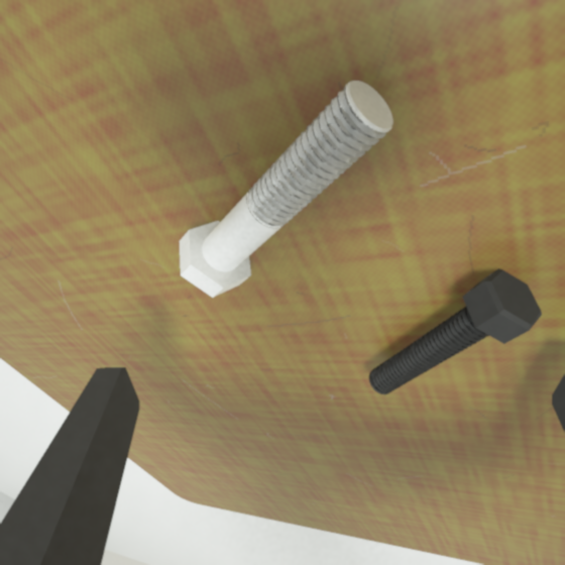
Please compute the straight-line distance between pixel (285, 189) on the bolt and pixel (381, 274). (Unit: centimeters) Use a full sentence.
Between pixel (285, 189) on the bolt and pixel (381, 274), the distance is 3.7 cm.
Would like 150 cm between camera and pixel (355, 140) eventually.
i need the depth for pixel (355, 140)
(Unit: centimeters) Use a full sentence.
Seen from the camera, pixel (355, 140) lies at a depth of 7 cm.
